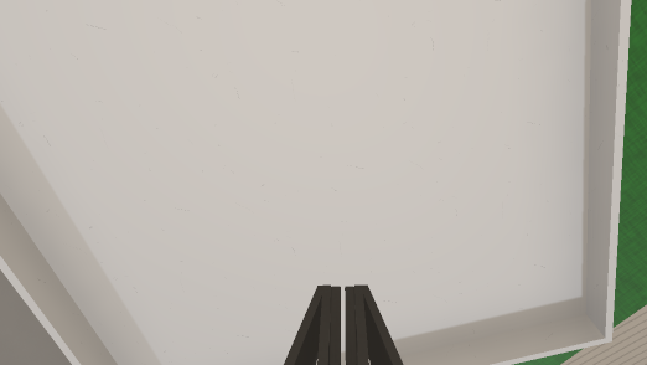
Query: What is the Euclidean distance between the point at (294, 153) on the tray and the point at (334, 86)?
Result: 0.04 m.
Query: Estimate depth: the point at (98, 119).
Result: 0.21 m.
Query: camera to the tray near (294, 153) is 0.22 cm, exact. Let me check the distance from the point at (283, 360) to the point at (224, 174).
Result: 0.137 m.
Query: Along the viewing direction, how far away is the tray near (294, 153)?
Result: 0.22 cm can't be right. It looks like about 0.219 m.
